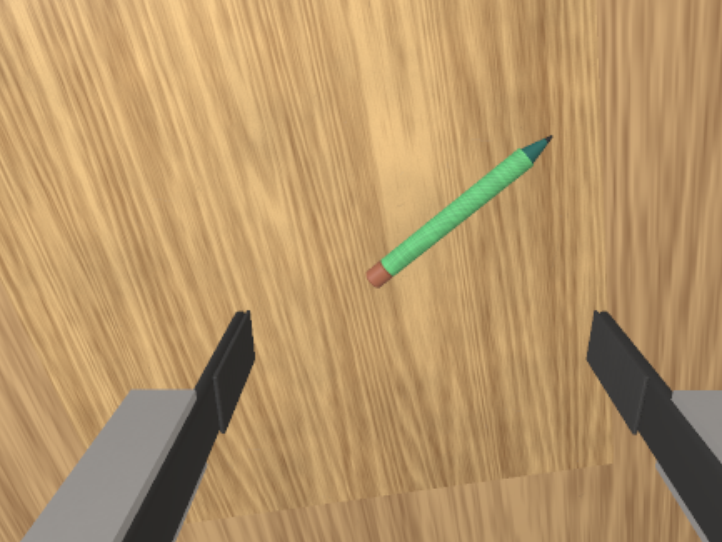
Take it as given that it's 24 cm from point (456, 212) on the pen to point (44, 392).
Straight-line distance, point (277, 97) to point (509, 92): 10 cm.
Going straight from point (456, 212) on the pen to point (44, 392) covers 24 cm.
